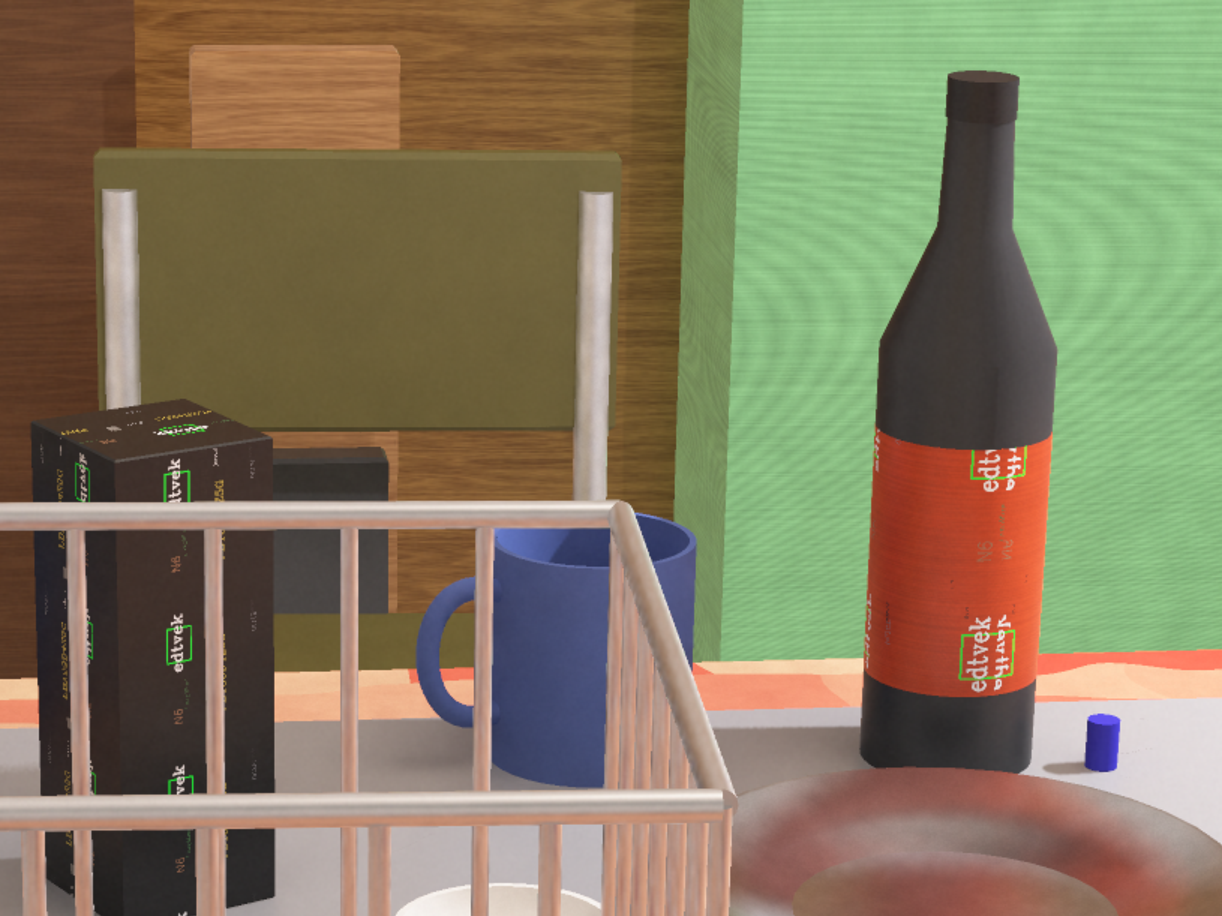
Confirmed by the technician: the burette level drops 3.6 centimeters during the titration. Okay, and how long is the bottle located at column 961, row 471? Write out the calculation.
Distance ~ 156.5 cm
Endpoints: (946, 767), (982, 71)
Span in the image = sqrt((982 - 946)**2 + (767 - 71)**2) = 697 px
Focal length ~ 3700 px
Physical span = distance * span in the image / focal length = 156.5 * 697 / 3700 = 29.5 cm
